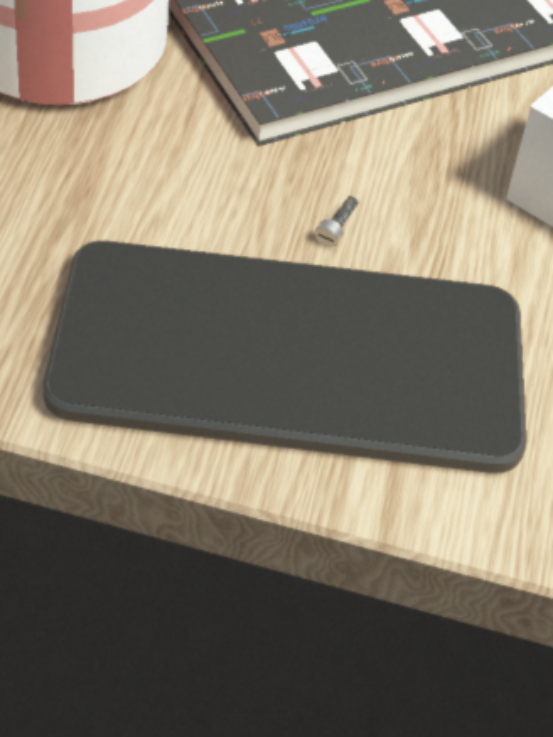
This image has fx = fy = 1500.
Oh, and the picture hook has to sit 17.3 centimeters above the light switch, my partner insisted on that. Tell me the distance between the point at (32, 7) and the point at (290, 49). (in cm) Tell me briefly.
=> From the point at (32, 7) to the point at (290, 49) it is 11 centimeters.
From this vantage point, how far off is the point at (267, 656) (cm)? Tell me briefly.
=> The point at (267, 656) is at a depth of 147.7 centimeters.
